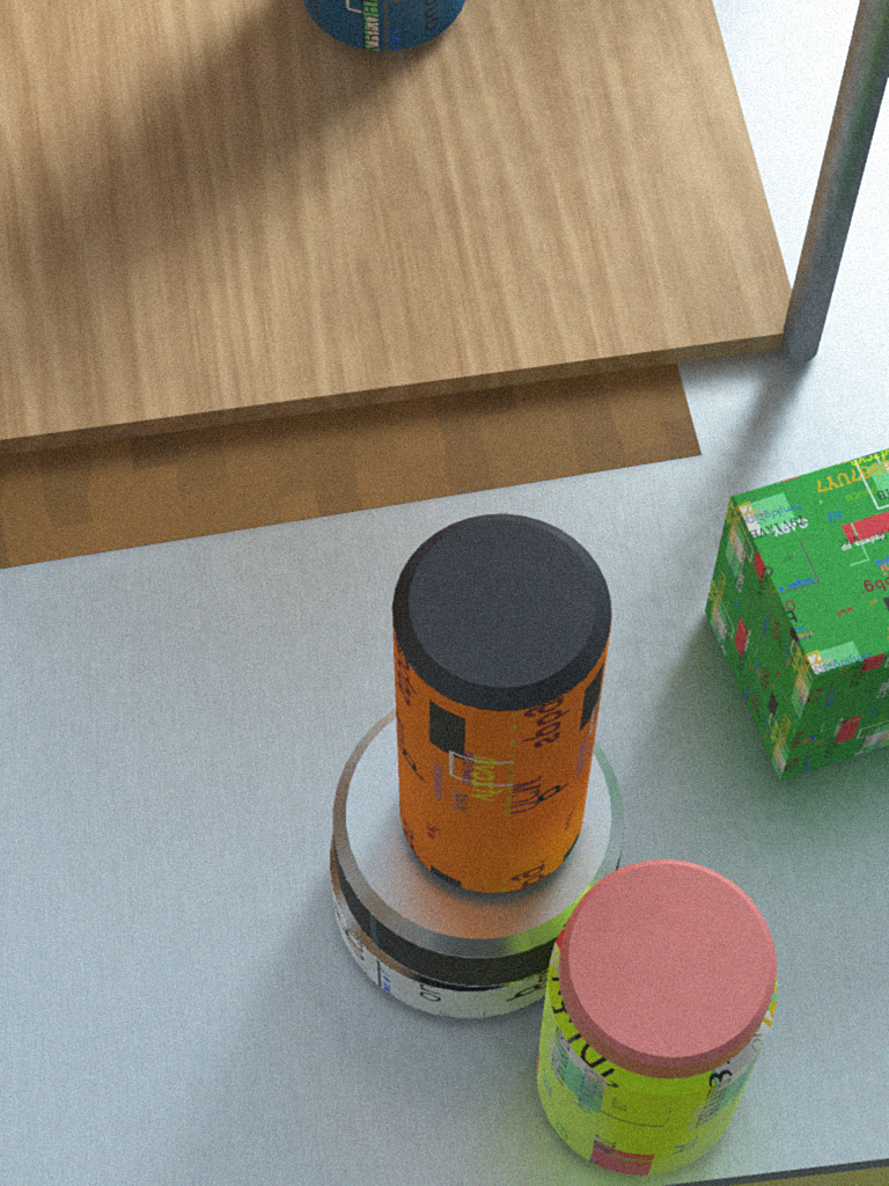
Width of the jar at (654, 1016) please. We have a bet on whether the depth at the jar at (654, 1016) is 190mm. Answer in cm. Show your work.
Distance ≈ 63.8 cm
Endpoints: (544, 1003), (768, 1032)
Size in the image = √((768 − 544)² + (1032 − 1003)²) = 226 px
Focal length ≈ 2390 px
Real size = distance × size in the image / focal length = 63.8 × 226 / 2390 = 6.0 cm
